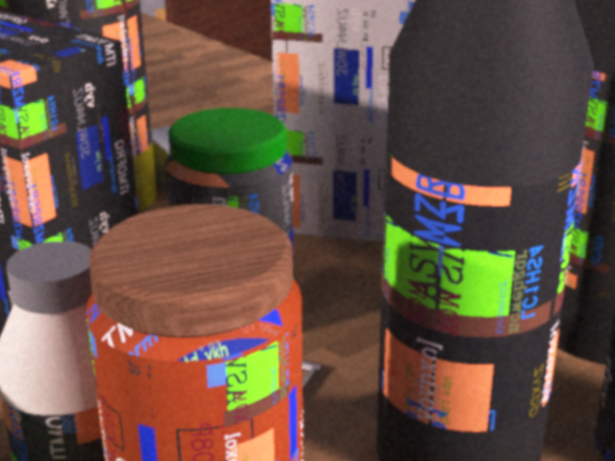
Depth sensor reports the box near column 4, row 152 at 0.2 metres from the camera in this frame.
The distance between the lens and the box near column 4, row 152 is 0.2 metres.
